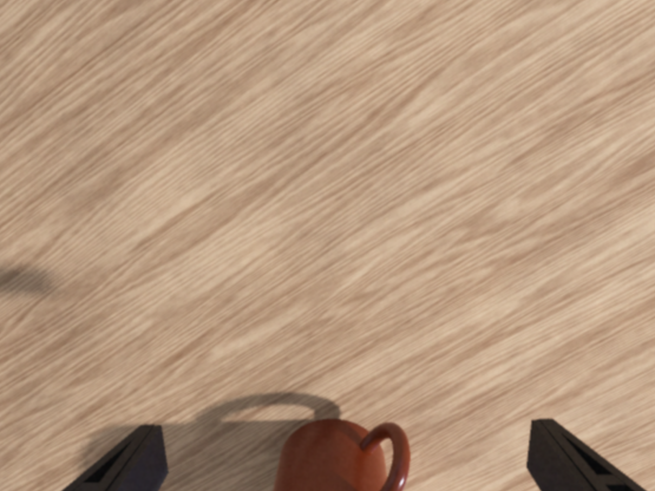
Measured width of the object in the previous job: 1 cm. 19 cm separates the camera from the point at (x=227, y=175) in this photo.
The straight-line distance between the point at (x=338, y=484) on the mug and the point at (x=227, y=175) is 15.4 cm.
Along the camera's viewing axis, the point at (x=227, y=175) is 19 cm out.
